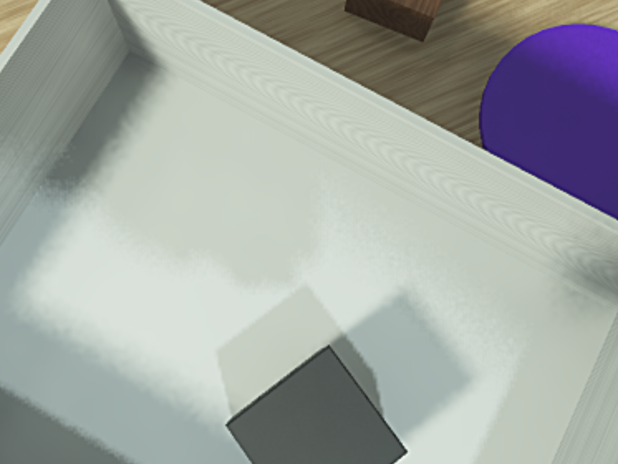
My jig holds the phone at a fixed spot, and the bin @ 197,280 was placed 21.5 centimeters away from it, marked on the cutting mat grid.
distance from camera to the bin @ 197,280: 21.5 centimeters
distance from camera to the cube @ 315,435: 17.9 centimeters
